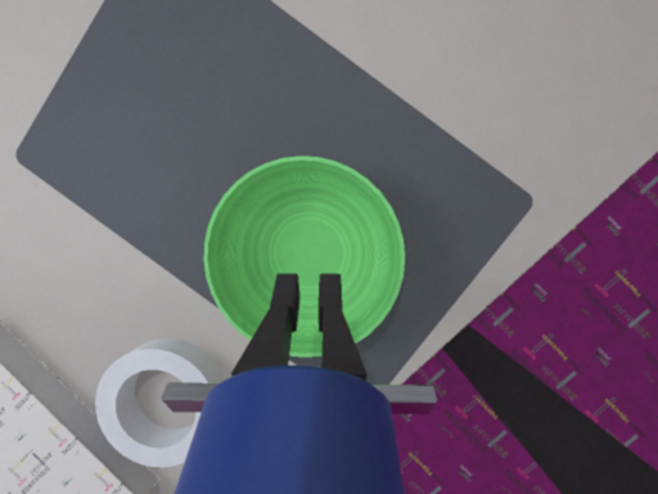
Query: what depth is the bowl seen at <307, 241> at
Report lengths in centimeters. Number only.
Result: 25.1
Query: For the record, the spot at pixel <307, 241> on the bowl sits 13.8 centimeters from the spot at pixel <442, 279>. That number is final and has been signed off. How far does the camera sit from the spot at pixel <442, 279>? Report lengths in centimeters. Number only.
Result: 26.8
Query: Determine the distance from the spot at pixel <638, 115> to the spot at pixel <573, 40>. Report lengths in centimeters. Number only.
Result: 9
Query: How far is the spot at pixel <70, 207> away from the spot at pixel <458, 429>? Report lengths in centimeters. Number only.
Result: 132.3
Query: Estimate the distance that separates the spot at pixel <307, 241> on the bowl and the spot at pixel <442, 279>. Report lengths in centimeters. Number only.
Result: 13.8
